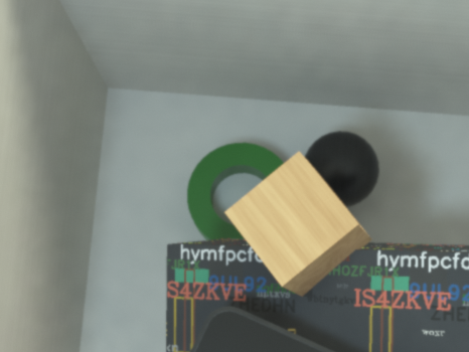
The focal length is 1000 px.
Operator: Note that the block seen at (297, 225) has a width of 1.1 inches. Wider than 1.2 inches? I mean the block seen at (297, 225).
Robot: No.
